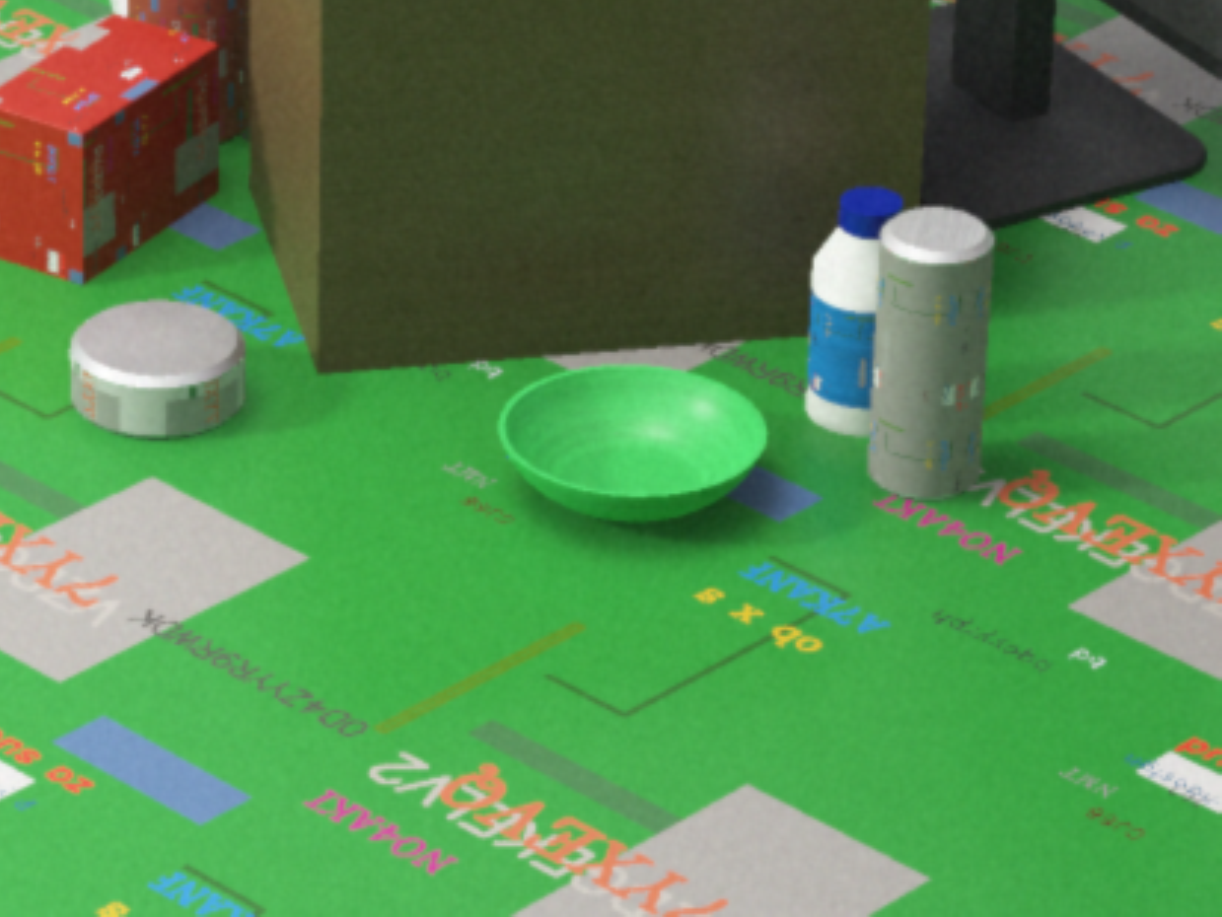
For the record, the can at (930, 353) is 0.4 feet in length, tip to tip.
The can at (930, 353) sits 9.1 feet from the camera.
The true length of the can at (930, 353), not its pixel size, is 0.4 feet.
